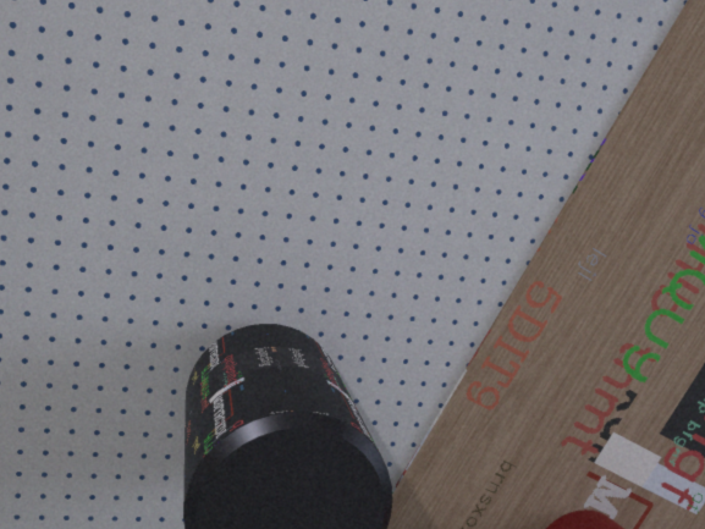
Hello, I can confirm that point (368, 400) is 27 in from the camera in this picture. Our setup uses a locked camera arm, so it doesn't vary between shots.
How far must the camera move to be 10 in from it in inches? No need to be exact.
It works out to 17 in.
